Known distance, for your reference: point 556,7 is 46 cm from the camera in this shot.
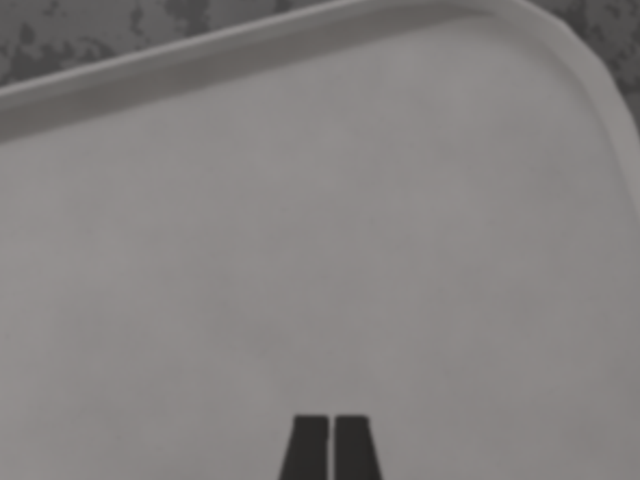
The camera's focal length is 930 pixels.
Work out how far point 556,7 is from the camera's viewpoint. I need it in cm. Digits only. 46
